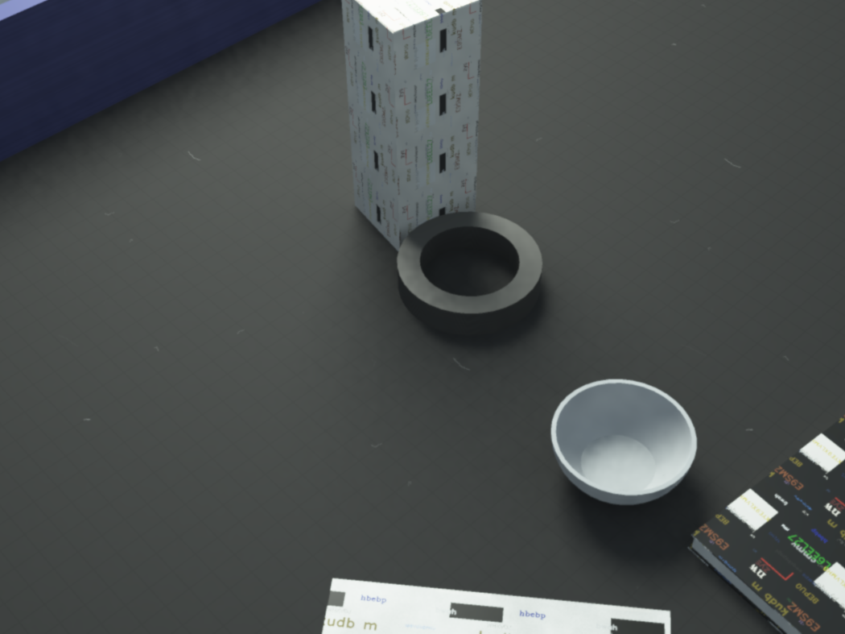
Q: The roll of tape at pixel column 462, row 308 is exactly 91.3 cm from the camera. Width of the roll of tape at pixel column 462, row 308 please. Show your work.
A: Distance = 91.3 cm (from the question)
Edge pixels: (397, 273), (541, 273)
Size in the image = 541 - 397 = 144 px
Focal length ≈ 1220 px
Real size = distance · size in the image / focal length = 91.3 · 144 / 1220 = 10.8 cm
